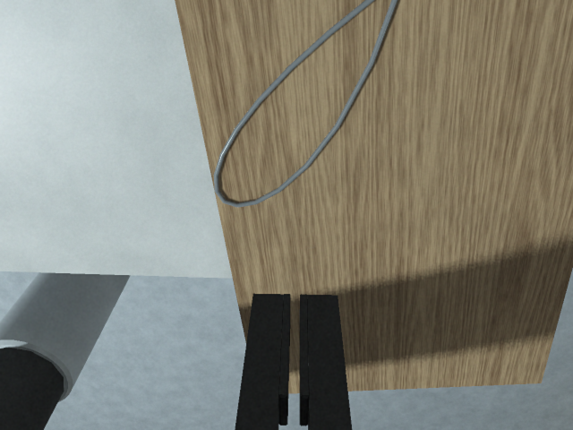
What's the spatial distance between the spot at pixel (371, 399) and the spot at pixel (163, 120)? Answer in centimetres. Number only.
174.5

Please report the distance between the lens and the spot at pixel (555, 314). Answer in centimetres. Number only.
38.8

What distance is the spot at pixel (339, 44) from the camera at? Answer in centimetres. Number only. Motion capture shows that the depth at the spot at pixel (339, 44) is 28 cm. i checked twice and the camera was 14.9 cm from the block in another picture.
28

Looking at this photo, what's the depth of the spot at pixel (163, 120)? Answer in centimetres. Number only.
31

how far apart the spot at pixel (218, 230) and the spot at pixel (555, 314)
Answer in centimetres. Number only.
29.1

